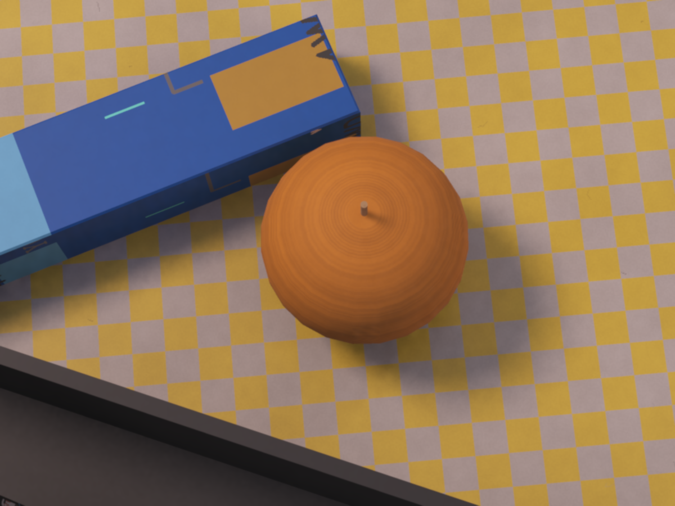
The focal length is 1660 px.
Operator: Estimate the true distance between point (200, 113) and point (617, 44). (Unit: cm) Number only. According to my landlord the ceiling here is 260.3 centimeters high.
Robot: 17.5
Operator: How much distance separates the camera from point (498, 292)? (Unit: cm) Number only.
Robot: 65.5
